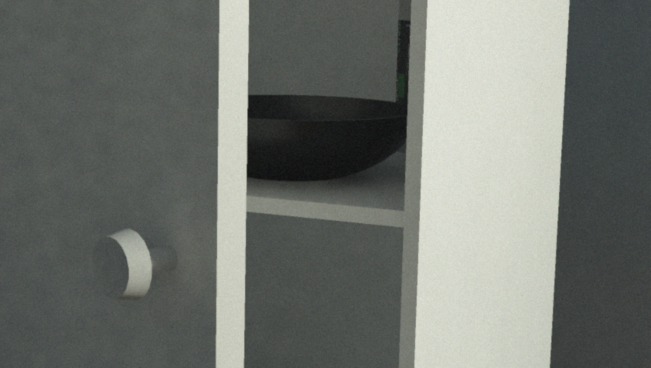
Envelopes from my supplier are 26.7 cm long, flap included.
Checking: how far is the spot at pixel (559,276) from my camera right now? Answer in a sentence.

The camera sees the spot at pixel (559,276) at a depth of 189.4 cm.

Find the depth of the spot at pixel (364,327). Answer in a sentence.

The spot at pixel (364,327) has a depth from the camera of 94.1 cm.

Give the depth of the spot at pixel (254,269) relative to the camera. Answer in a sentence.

The spot at pixel (254,269) is at a depth of 96.9 cm.

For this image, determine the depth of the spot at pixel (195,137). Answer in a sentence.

The spot at pixel (195,137) is at a depth of 48 cm.

